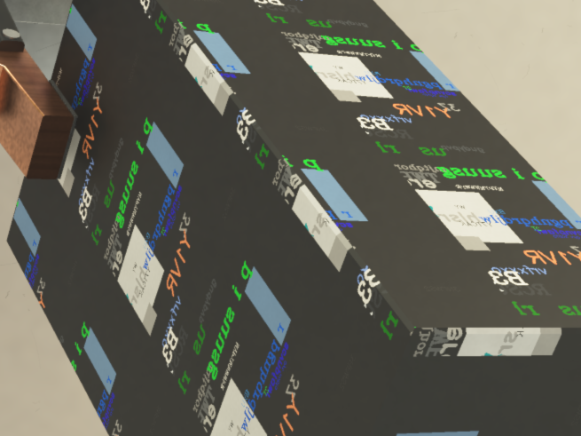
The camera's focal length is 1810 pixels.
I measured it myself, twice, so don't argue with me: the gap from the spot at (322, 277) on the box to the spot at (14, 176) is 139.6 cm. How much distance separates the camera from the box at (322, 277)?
34.3 cm.

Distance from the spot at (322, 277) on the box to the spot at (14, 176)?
139.6 cm.

